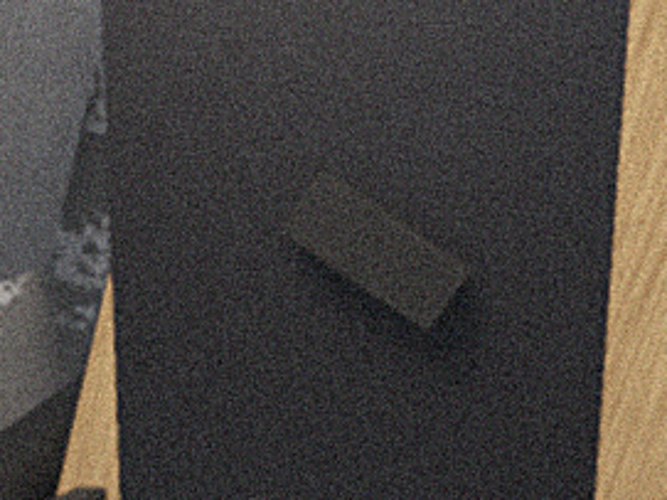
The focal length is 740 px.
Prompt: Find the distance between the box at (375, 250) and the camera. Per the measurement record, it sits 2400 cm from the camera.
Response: It looks closer to 42.5 cm, so I'd double-check that 2400 cm.

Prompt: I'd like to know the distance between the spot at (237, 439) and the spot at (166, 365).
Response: 6.6 cm

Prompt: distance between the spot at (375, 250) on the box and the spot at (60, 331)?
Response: 94.9 cm

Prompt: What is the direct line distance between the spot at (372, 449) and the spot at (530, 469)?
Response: 10 cm

